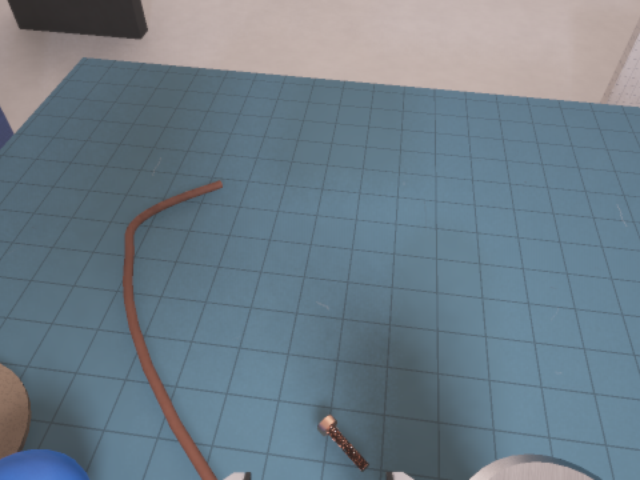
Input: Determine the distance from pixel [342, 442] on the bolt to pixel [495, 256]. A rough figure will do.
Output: 0.19m
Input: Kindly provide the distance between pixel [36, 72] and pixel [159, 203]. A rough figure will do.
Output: 1.96m
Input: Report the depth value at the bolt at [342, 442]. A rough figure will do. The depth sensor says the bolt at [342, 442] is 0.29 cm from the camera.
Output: That 0.29 cm doesn't fit this picture. I'd estimate 0.29m.
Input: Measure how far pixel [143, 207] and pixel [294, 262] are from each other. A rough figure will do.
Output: 0.13m
